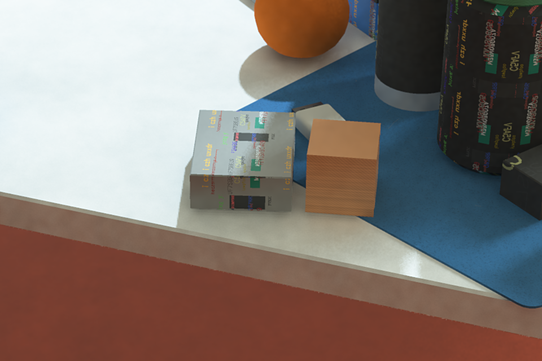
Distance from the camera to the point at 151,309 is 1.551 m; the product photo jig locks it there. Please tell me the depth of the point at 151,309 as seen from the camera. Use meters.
1.551 m
